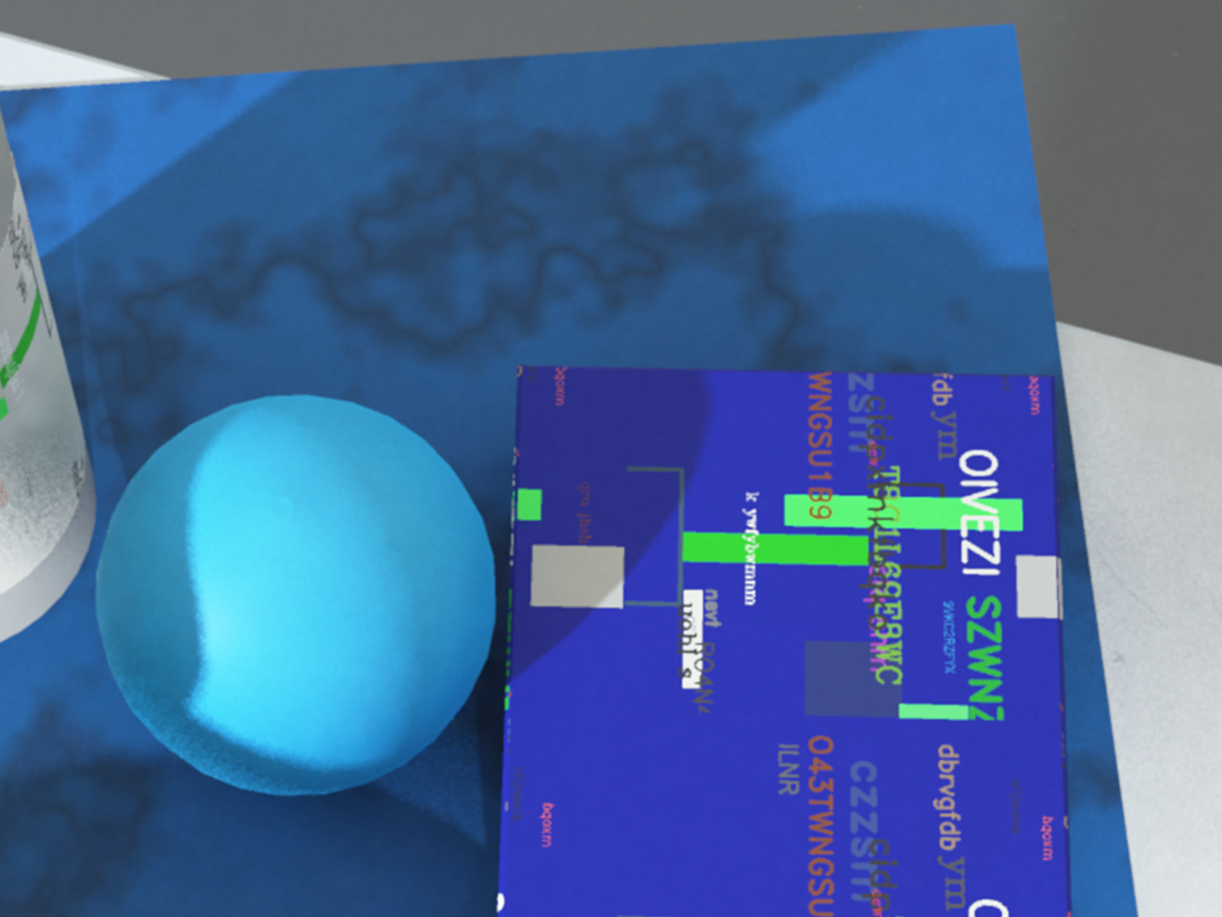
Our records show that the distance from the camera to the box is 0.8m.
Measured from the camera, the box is 0.8m away.
